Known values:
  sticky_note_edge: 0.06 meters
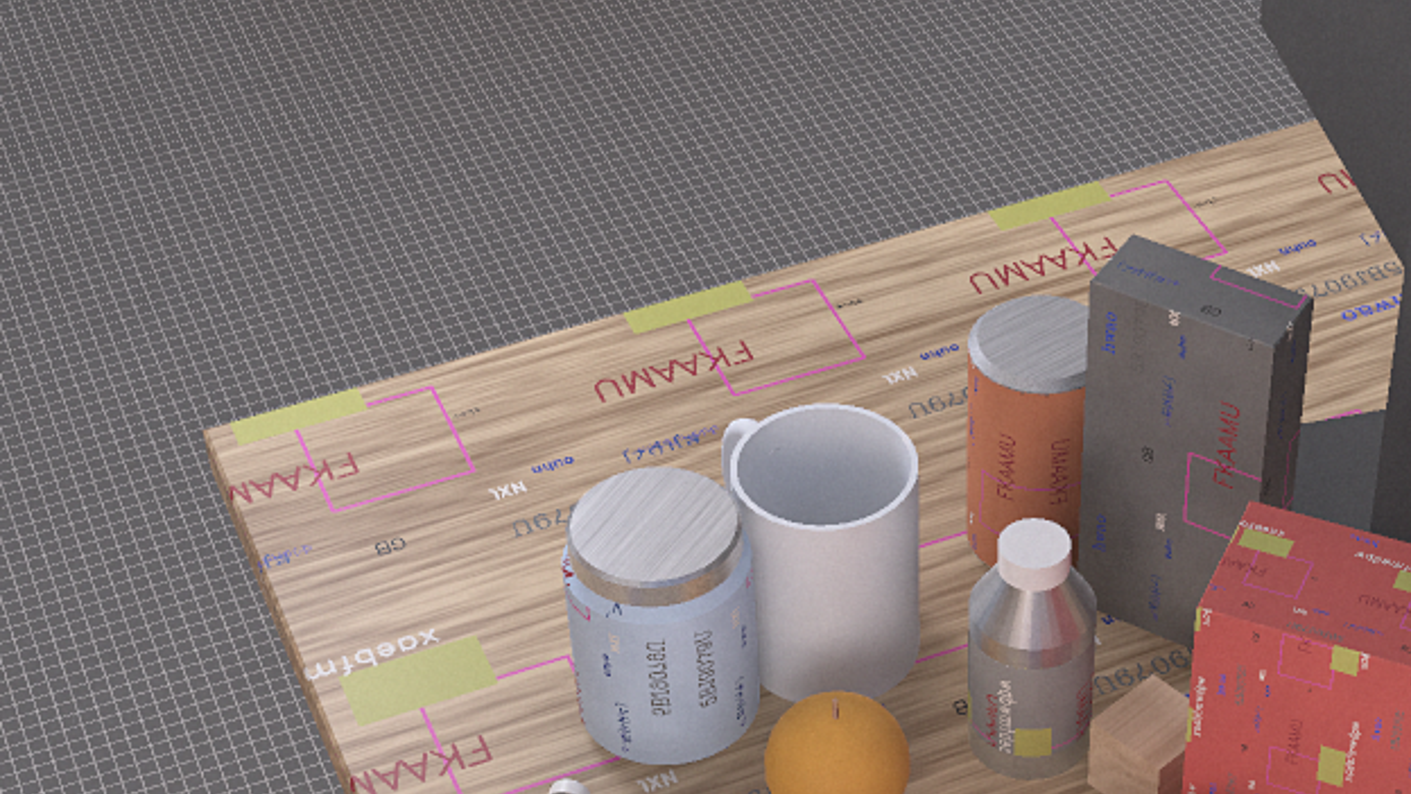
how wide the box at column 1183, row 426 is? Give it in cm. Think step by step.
Distance from the camera ≈ 131.2 cm
Edges: (1083, 433), (1297, 456)
Apparent size = √((1297 − 1083)² + (456 − 433)²) = 215 px
Focal length ≈ 3060 px
Actual size = distance from the camera × apparent size ÷ focal length = 131.2 × 215 ÷ 3060 = 9.2 cm
